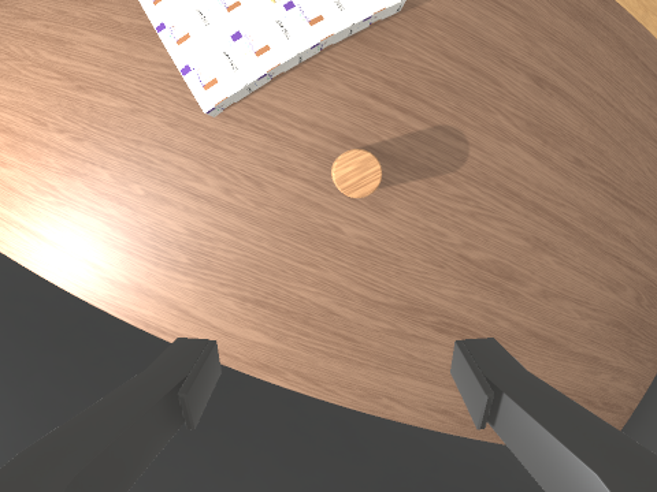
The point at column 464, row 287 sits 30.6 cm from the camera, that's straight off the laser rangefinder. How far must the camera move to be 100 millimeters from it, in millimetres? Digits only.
206
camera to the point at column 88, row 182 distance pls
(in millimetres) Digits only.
279
